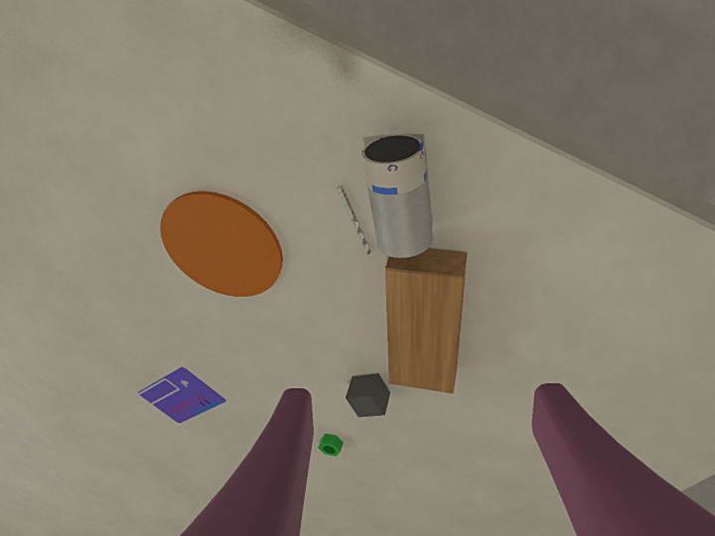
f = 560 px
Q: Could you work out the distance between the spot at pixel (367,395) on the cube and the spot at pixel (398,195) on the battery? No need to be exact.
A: 19 cm.
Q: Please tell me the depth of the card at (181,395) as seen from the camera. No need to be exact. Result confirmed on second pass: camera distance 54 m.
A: 54 m can't be right. It looks like about 54 cm.
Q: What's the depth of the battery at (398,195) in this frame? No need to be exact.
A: 29 cm.
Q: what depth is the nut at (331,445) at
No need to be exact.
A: 51 cm.
